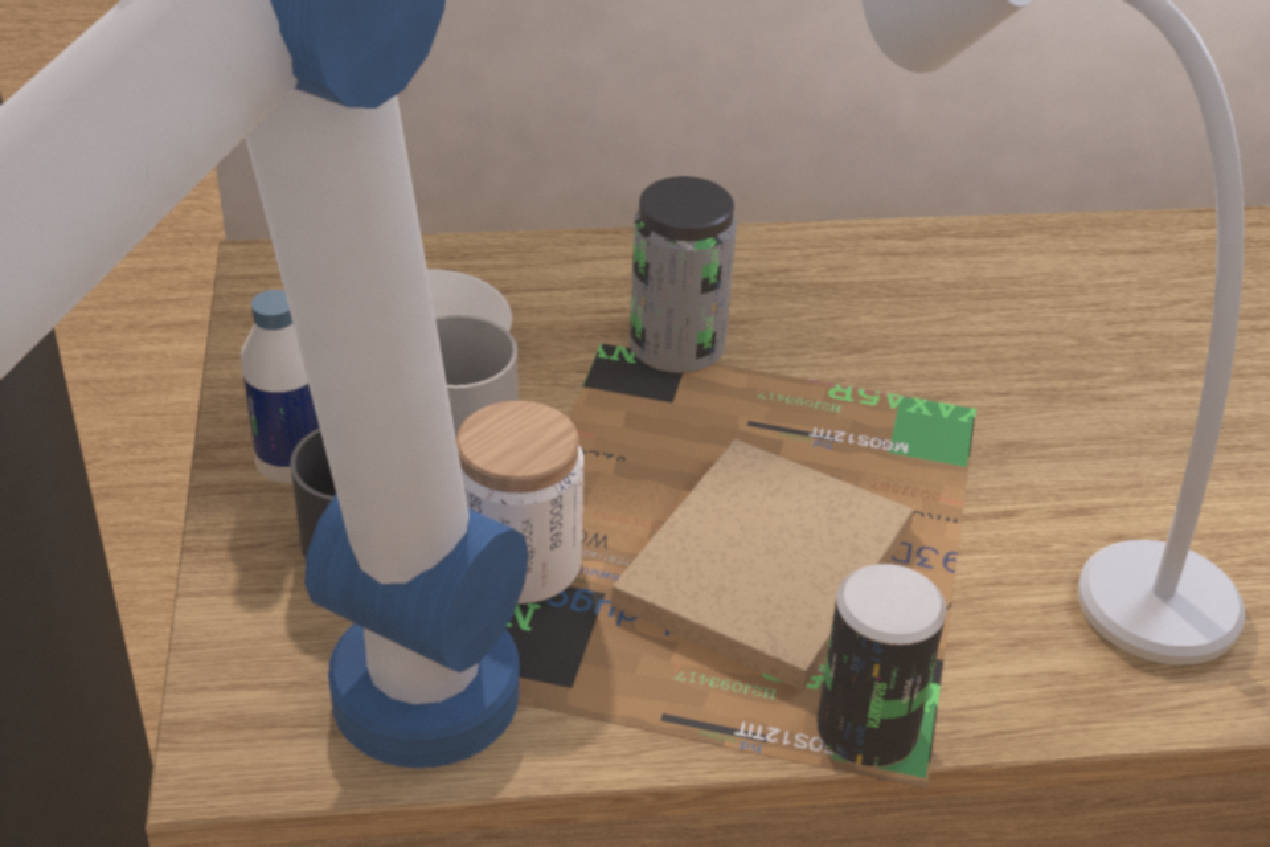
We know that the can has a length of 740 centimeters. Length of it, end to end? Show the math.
740 centimeters can't be right, so I'll go by the picture.
Distance from the camera ≈ 104.4 cm
Edges: (864, 765), (897, 565)
Size in pixels = √((897 - 864)² + (765 - 565)²) = 203 px
Focal length ≈ 1690 px
Real size = distance from the camera × size in pixels / focal length = 104.4 × 203 / 1690 = 12.5 cm
